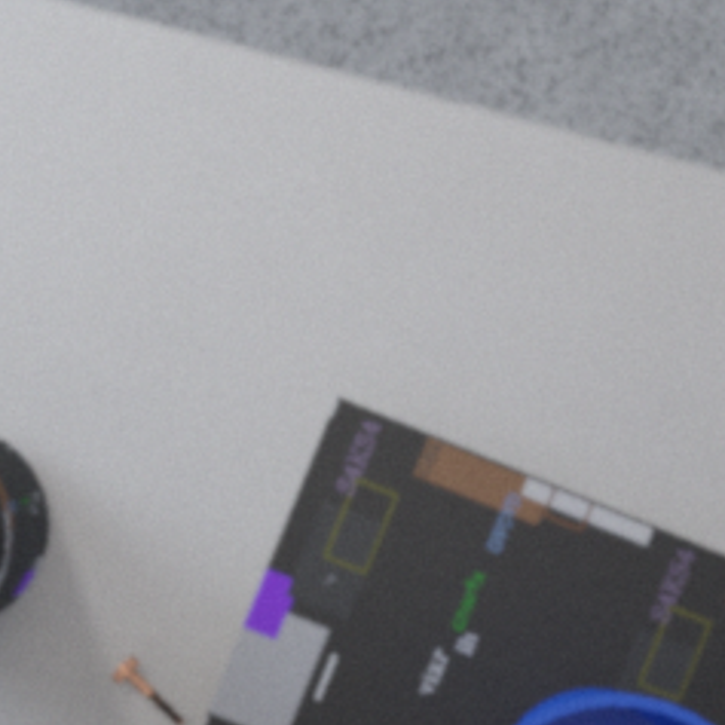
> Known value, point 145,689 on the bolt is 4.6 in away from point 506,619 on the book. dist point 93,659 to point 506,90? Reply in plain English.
I get 30.1 in.
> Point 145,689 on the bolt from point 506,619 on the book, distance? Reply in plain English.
That's given as 4.6 in.
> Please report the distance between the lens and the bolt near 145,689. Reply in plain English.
It's 20 in away.
